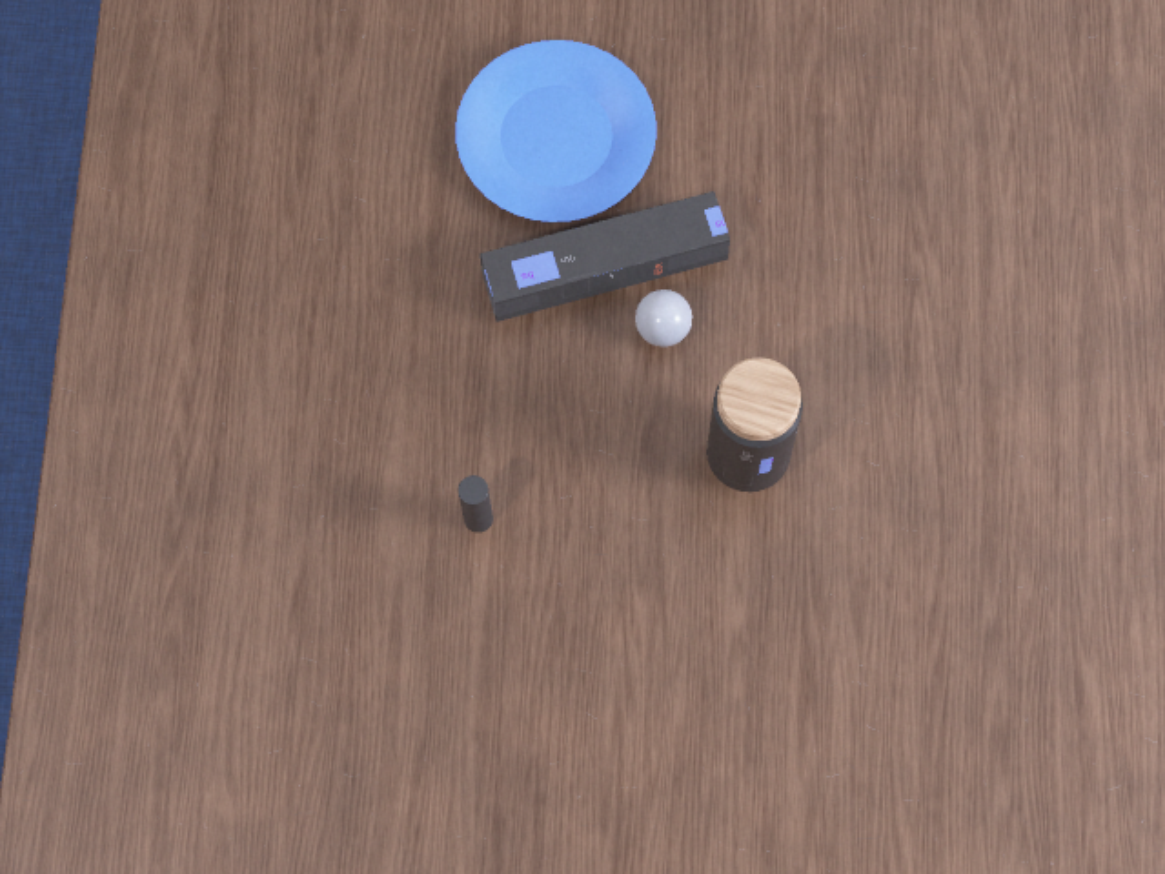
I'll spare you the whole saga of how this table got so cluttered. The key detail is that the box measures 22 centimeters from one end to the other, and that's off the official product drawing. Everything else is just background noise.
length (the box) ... 22 centimeters
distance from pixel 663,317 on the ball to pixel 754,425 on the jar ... 19 centimeters
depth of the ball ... 197 centimeters
